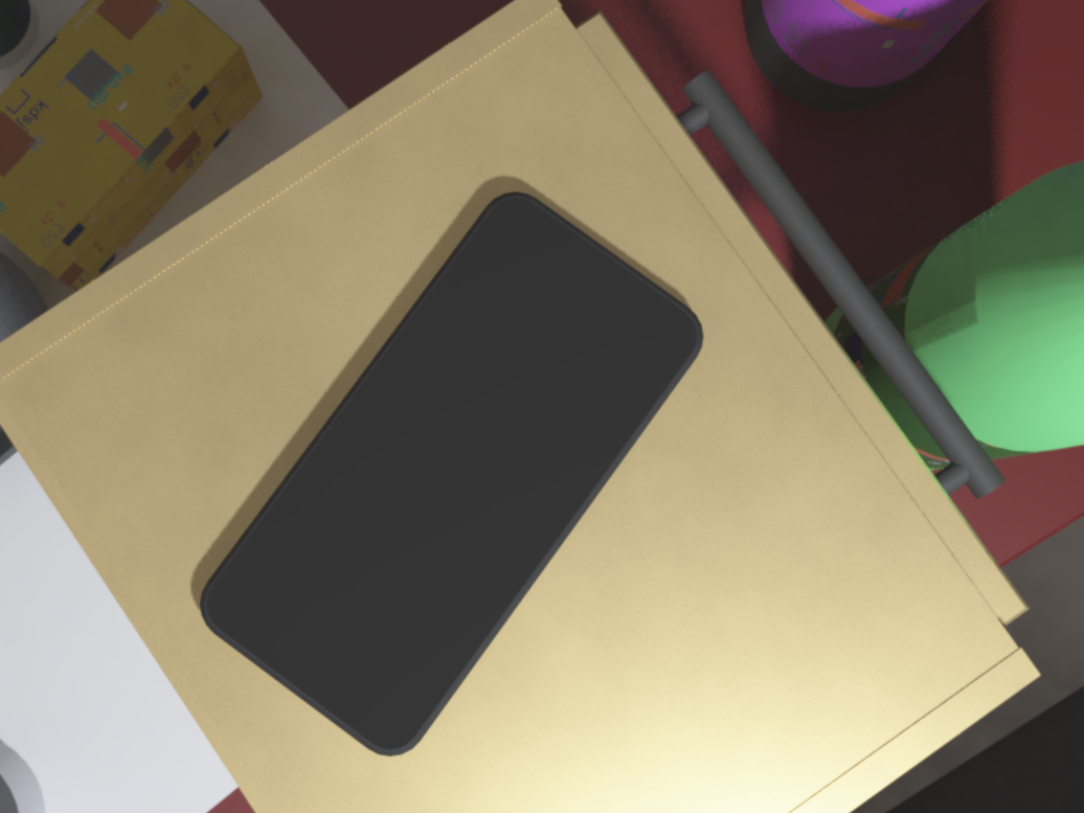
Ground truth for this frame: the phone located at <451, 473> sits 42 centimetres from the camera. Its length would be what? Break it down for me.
Distance from the camera = 42.0 cm, as given
Edge pixels: (292, 691), (610, 252)
Size in the image = sqrt((610 - 292)^2 + (691 - 252)^2) = 542 px
Focal length ≈ 1560 px
Actual size = distance from the camera * size in the image / focal length = 42.0 * 542 / 1560 = 14.6 cm
